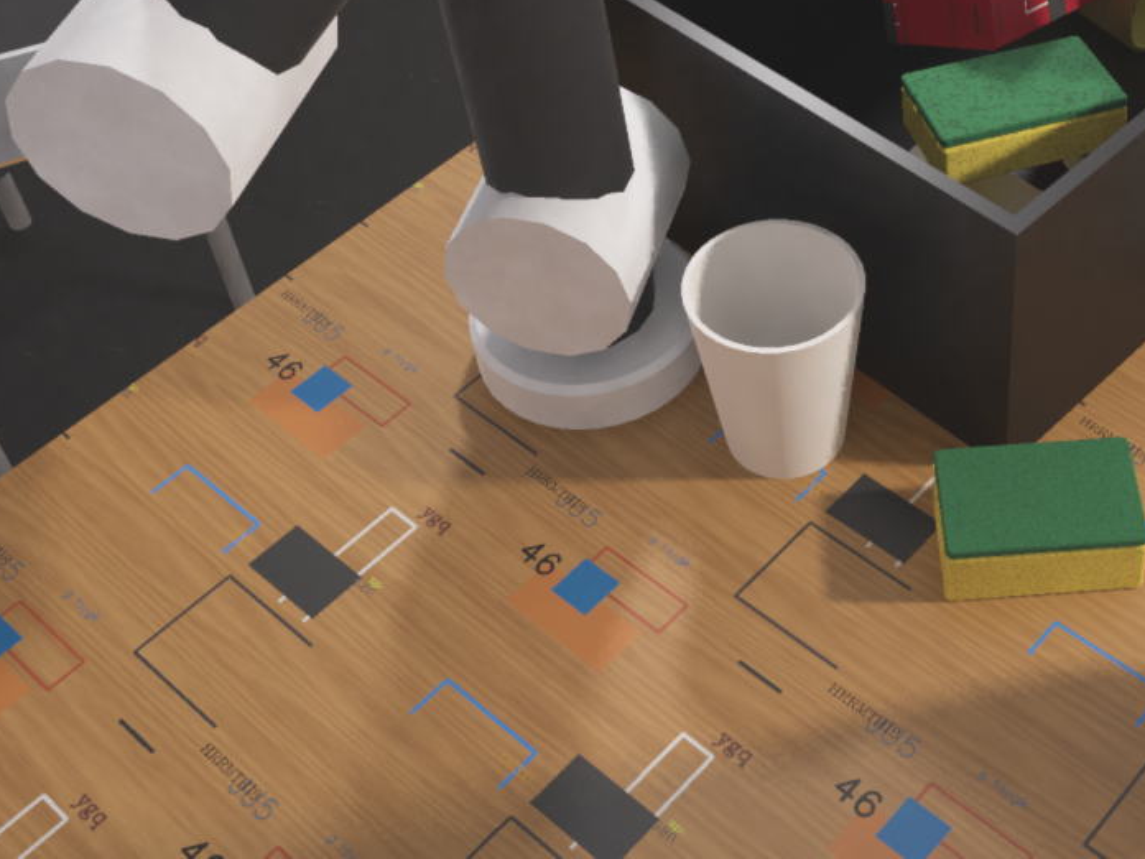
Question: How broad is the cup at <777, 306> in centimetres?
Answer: 8 cm

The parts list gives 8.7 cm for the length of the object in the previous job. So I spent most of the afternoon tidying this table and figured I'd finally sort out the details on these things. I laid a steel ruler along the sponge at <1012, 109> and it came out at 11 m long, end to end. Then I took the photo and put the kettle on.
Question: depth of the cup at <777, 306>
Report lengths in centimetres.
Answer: 95 cm

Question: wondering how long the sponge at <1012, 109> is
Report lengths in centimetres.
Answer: Roughly 11 cm. The 11 m figure must have the wrong number or unit.

